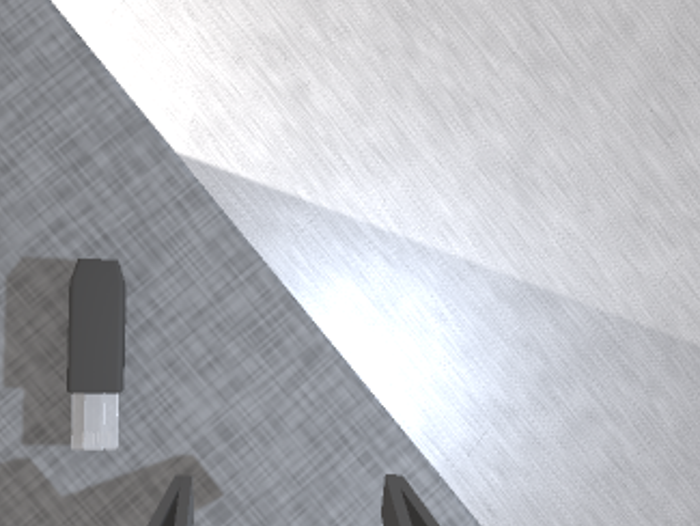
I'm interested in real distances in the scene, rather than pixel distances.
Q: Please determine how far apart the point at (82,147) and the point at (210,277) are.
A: 0.05 meters
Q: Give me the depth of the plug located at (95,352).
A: 0.18 meters
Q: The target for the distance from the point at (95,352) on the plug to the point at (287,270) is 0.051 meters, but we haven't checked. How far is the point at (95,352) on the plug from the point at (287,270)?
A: 0.773 meters
